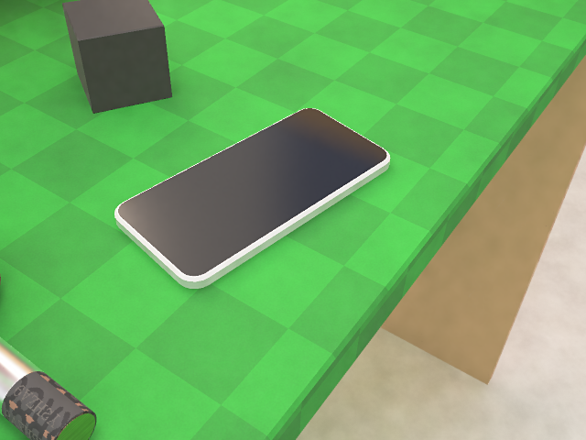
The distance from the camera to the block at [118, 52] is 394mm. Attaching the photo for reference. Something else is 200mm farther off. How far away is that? 594mm.
